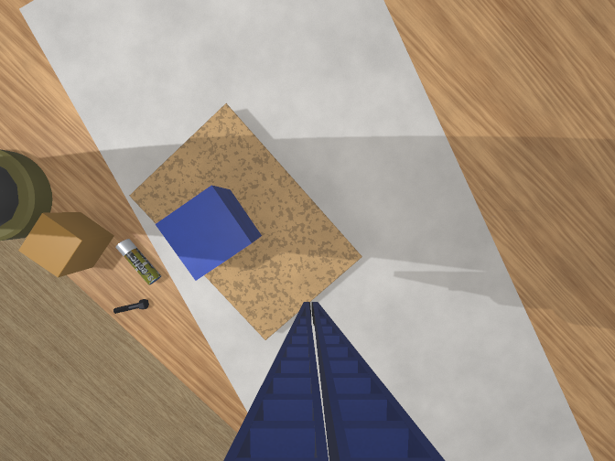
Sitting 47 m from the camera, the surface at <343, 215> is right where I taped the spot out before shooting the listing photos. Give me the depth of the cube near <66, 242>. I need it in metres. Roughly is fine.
about 0.23 m
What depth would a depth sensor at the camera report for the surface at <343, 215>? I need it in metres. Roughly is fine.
I think there's been a mix-up: it looks like 0.27 m, not 47 m.
